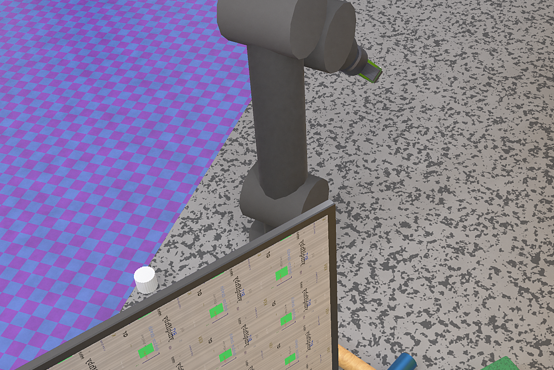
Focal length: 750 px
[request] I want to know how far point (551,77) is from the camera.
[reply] The camera is separated from point (551,77) by 1507 millimeters.
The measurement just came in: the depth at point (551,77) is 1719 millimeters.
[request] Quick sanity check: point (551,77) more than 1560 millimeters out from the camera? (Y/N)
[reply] Y
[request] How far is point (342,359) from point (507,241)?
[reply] The straight-line distance between point (342,359) and point (507,241) is 408 millimeters.
